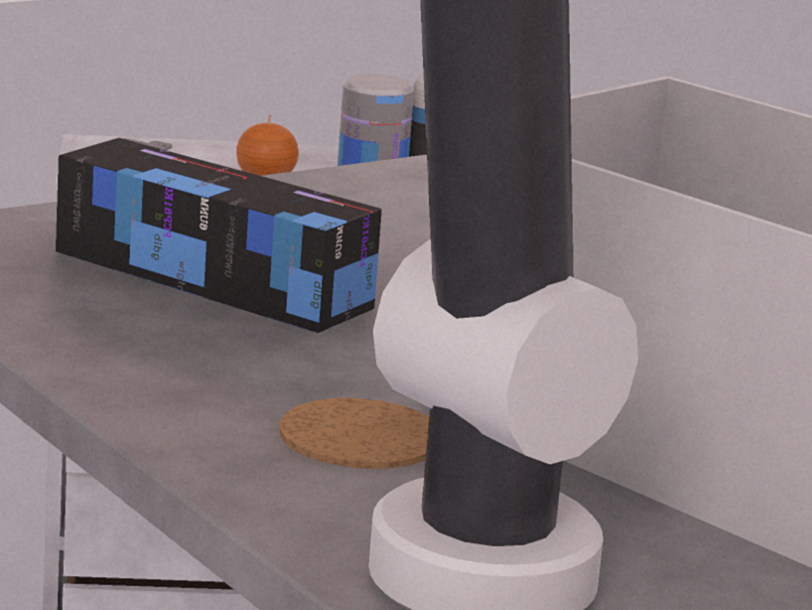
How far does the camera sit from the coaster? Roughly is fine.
around 1.3 m

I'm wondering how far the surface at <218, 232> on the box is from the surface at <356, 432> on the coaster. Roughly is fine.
around 0.2 m

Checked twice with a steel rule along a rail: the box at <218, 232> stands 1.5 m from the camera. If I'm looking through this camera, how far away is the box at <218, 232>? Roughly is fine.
1.5 m

